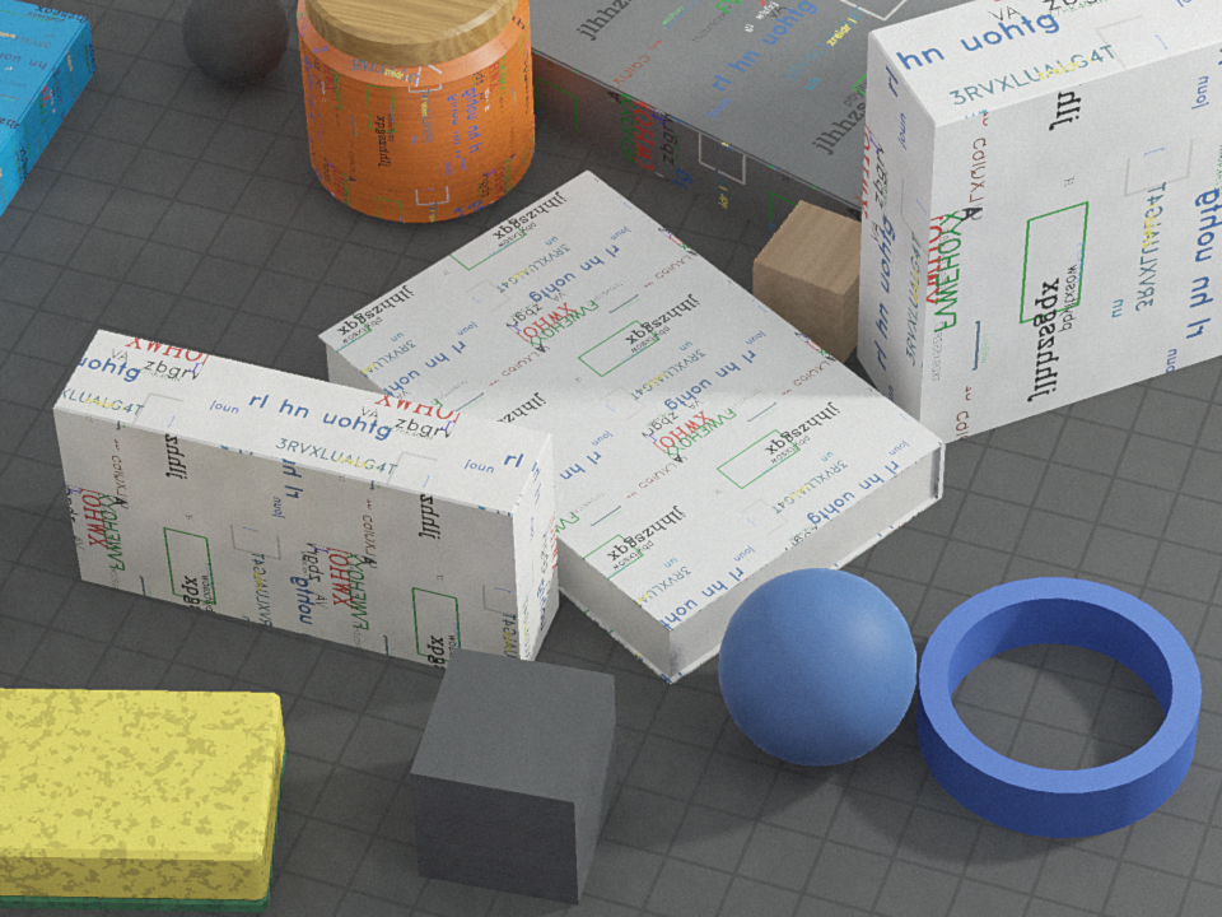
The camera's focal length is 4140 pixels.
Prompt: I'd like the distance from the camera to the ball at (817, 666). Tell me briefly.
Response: Roughly 4.5 ft.

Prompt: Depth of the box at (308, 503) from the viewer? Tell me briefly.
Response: Around 4.6 ft.

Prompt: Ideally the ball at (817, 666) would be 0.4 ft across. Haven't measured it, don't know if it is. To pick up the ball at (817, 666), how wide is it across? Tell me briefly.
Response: The ball at (817, 666): about 0.2 ft.

